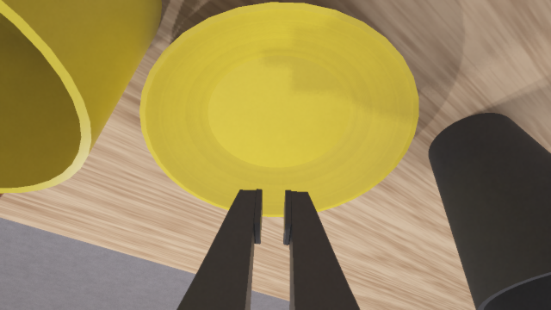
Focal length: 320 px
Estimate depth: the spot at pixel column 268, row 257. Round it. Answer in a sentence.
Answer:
The spot at pixel column 268, row 257 is at a depth of 36 cm.
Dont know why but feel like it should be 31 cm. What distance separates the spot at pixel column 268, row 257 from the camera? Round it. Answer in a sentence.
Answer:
Measured from the camera, the spot at pixel column 268, row 257 is 36 cm away.
